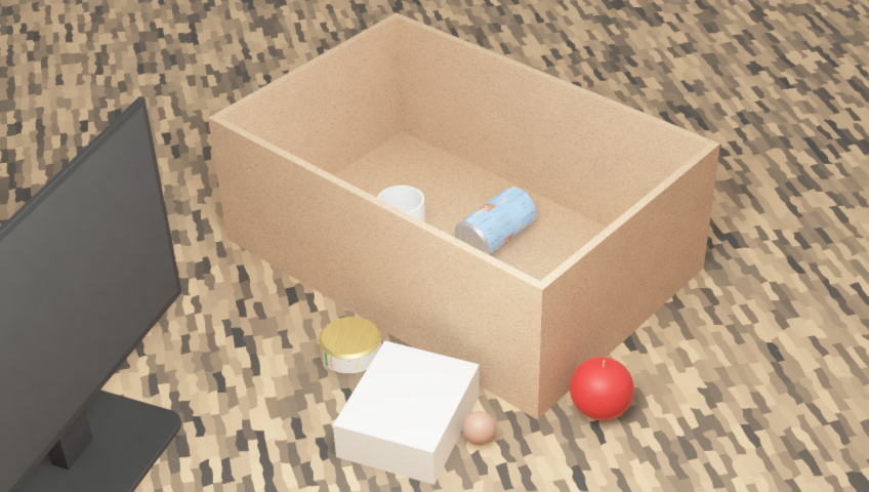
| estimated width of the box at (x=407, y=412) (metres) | 0.14 |
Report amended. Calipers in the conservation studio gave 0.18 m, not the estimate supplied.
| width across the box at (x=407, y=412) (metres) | 0.18 |
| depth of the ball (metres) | 2.02 |
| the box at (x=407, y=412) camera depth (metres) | 2.01 |
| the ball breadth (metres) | 0.05 |
